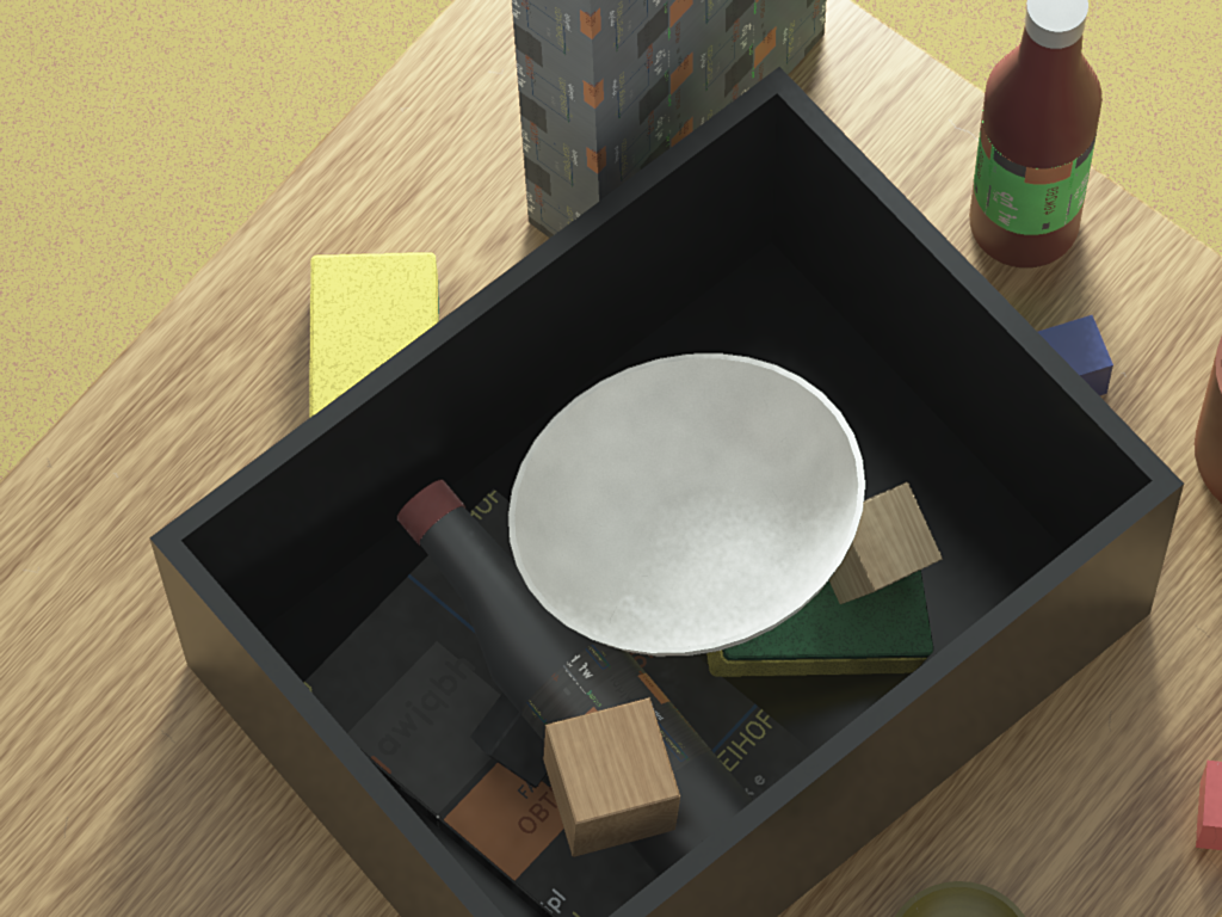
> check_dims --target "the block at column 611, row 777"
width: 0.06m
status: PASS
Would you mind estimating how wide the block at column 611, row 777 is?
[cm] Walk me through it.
Physical size: about 6.0 cm (as stated)
So the width is 6.0 cm.
